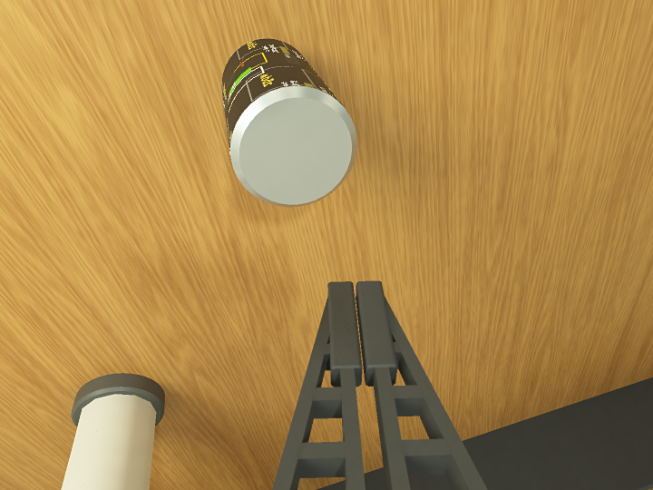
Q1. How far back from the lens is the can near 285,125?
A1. Approximately 20.8 cm.

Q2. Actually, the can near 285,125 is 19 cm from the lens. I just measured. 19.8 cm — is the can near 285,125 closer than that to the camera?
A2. Yes.

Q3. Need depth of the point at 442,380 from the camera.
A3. Approximately 54.3 cm.

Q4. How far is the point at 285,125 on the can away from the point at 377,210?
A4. Approximately 18.8 cm.

